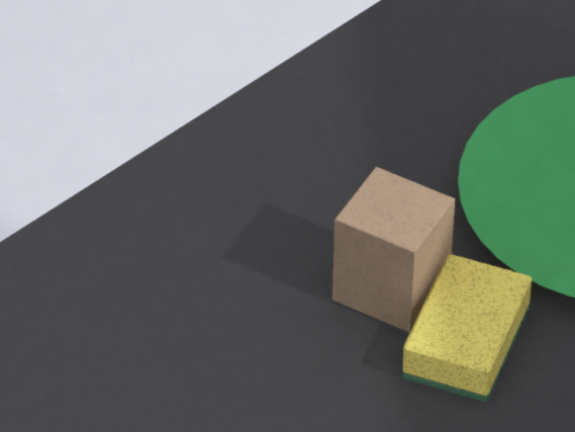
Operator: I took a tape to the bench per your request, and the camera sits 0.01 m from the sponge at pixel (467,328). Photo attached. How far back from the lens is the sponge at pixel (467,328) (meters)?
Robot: Roughly 2.54 m. The 0.01 m figure must have the wrong number or unit.
